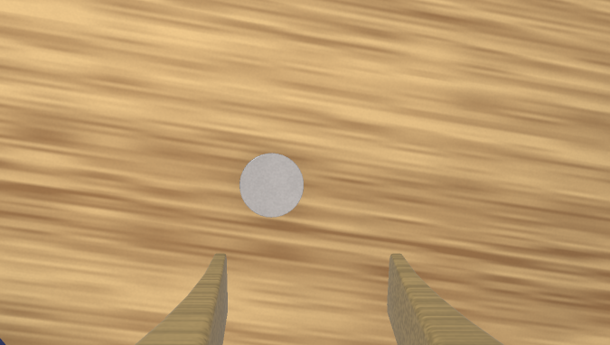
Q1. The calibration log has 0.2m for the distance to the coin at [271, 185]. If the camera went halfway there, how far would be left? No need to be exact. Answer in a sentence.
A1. That would be 0.1m.

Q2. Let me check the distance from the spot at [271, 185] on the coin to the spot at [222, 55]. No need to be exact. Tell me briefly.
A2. Straight line: 0.04m.

